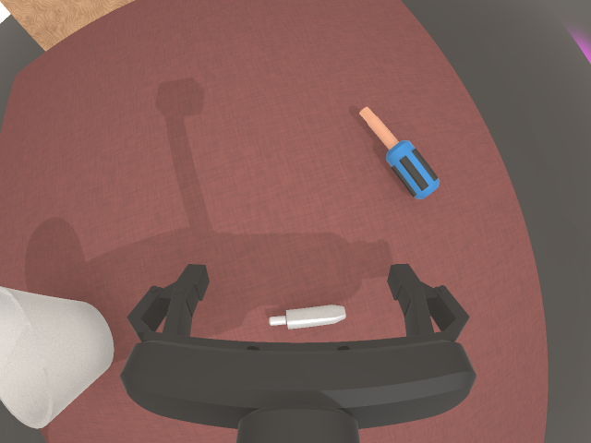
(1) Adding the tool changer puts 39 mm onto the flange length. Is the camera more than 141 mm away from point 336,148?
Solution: Yep
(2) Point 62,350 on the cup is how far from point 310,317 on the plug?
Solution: About 148 mm
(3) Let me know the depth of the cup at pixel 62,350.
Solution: About 97 mm
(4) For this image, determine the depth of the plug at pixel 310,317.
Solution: About 156 mm
